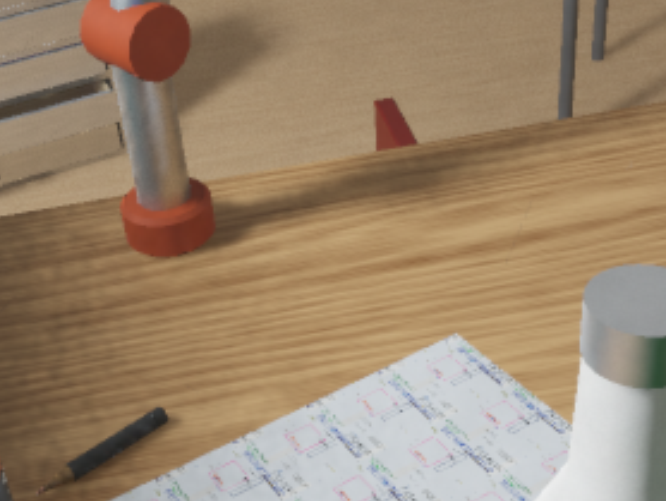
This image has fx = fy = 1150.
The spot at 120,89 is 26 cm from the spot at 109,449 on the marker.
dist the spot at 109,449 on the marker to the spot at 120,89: 26 cm
